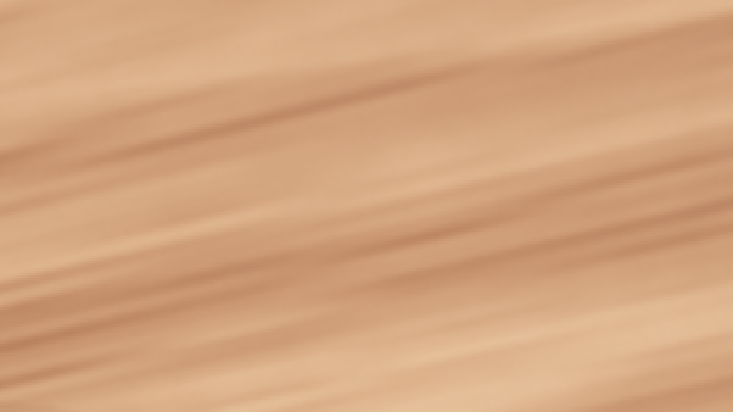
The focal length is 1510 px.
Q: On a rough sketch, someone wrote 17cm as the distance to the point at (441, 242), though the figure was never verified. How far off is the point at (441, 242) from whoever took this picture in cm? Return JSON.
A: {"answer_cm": 20}
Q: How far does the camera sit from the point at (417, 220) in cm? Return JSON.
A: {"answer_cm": 19.9}
